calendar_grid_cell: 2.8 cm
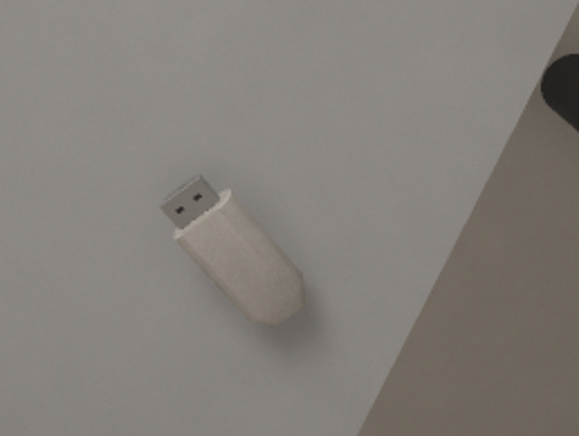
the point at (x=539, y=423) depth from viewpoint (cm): 133.6
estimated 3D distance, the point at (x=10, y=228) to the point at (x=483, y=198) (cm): 101.1
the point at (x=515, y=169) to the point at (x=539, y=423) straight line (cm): 46.9
